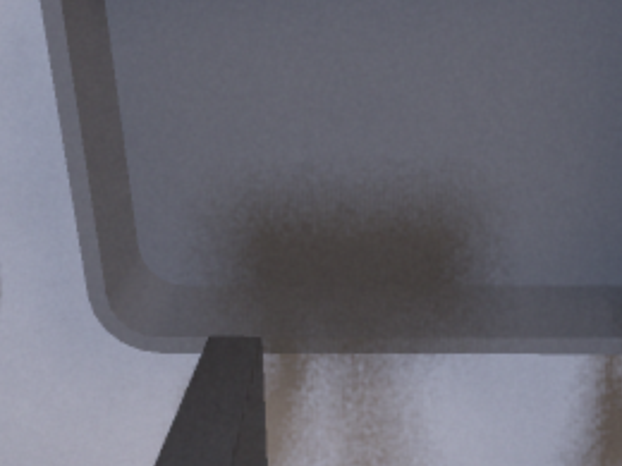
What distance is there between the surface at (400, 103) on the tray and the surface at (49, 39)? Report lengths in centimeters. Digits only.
7.8
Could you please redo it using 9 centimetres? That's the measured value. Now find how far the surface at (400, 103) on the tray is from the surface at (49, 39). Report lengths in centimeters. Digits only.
9
